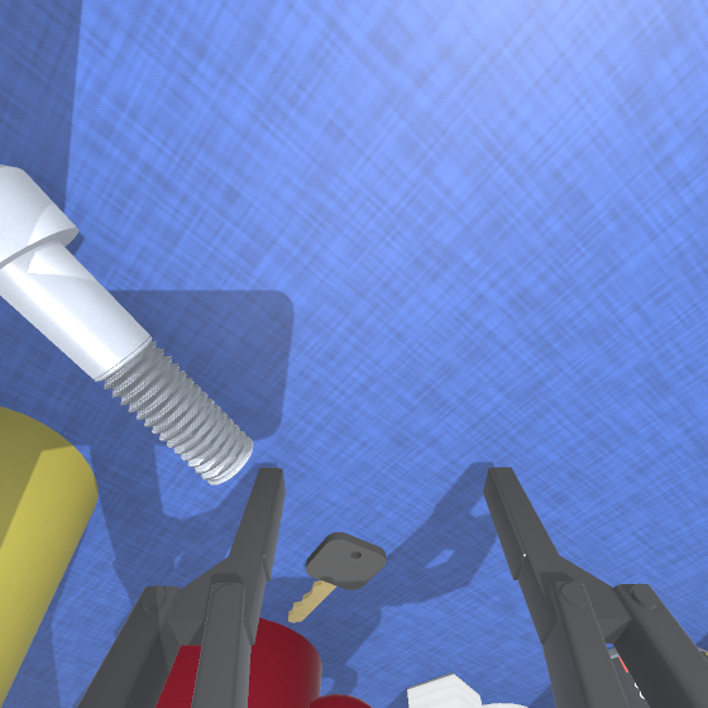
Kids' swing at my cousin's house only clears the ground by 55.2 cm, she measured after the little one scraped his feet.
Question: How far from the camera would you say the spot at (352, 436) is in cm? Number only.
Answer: 12.1

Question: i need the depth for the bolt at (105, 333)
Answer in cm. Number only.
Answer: 8.5

